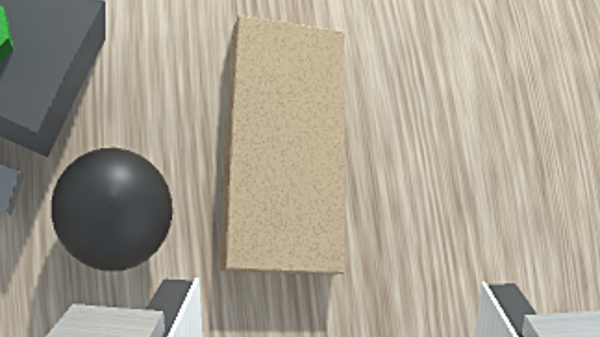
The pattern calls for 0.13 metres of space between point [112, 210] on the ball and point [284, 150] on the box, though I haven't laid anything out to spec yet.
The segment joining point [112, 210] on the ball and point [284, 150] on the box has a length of 0.12 metres.
